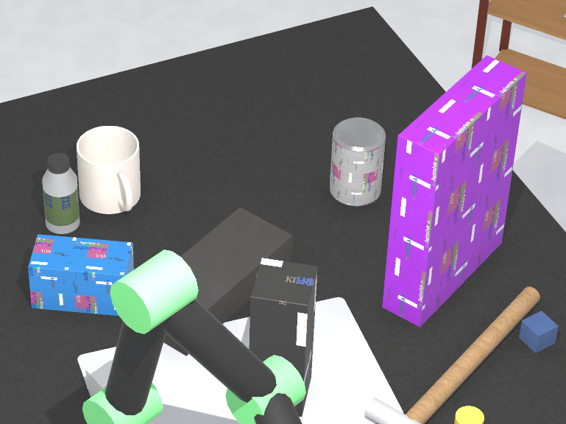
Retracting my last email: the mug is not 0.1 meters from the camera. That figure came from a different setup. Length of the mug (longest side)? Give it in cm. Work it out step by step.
Depth ≈ 257.7 cm
Endpoints: (107, 126), (110, 213)
Size in pixels = √((110 − 107)² + (213 − 126)²) = 87 px
Focal length ≈ 1810 px
Real size = depth × size in pixels ÷ focal length = 257.7 × 87 ÷ 1810 = 12.4 cm
